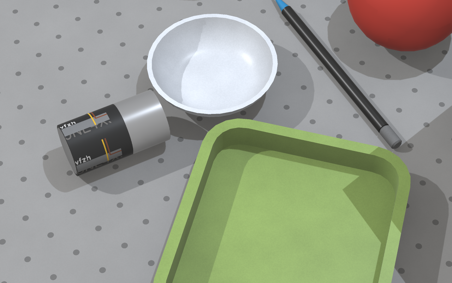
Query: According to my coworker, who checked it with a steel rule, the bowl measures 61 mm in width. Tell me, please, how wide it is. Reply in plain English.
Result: Measured across, the bowl comes to 61 mm.
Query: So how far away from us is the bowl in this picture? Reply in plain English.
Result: Along the camera's viewing axis, the bowl is 494 mm out.
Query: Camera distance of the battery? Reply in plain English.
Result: Relative to the camera, the battery sits at a depth of 447 mm.
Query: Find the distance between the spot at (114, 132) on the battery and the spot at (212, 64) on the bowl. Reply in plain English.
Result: Measured in 3D, the distance from the spot at (114, 132) on the battery to the spot at (212, 64) on the bowl is 72 mm.
